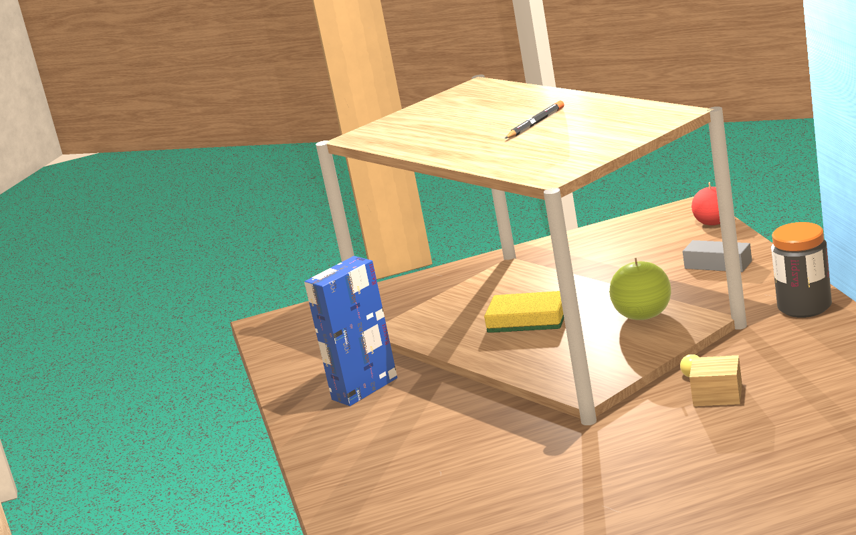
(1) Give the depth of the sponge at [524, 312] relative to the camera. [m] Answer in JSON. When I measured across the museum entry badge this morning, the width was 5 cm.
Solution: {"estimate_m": 2.09}
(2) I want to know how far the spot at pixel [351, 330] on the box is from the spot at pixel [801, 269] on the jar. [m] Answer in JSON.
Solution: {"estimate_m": 0.59}
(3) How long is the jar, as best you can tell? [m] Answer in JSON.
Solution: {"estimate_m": 0.12}
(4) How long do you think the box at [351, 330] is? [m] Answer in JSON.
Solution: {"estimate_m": 0.18}
